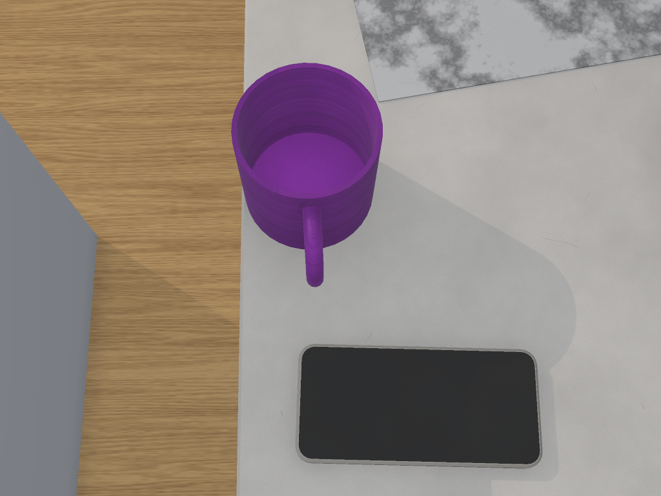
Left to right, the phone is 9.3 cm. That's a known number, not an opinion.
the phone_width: 9.3 cm
